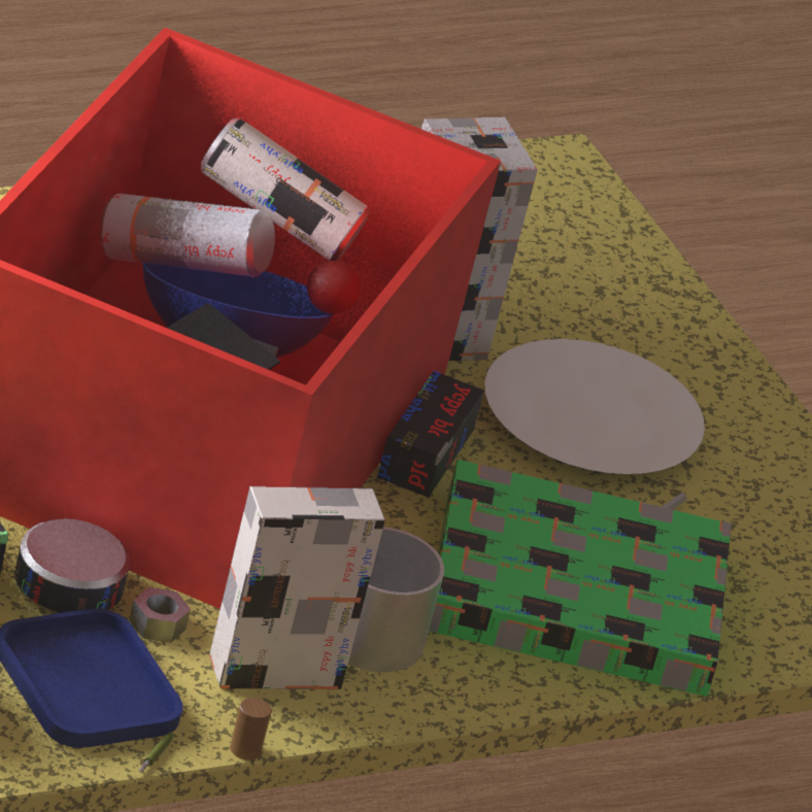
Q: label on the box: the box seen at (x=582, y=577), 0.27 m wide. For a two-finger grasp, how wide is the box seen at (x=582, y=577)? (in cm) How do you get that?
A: Real size ~ 27.0 cm (given)
So the width is 27.0 cm.
